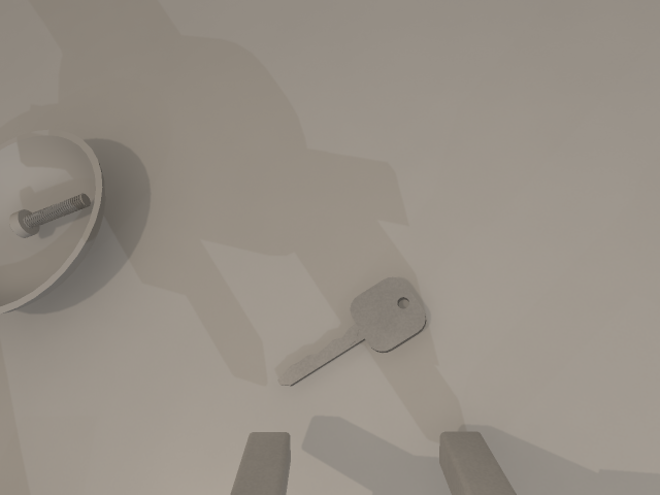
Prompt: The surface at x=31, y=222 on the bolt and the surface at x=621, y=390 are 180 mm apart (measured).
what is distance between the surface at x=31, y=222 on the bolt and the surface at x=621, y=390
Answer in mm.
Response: 180 mm

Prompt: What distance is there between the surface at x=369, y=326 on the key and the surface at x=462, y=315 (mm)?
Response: 25 mm

